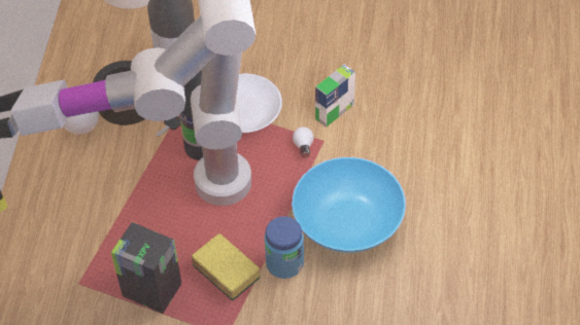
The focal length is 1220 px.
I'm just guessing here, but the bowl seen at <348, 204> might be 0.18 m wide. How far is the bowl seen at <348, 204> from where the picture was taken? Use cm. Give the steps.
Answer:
Physical size: about 18.3 cm
Edge pixels: (293, 205), (405, 205)
Size in the image = 405 - 293 = 112 px
Depth = focal length * physical size / size in the image = 1220 * 18.3 / 112 = 199.3 cm
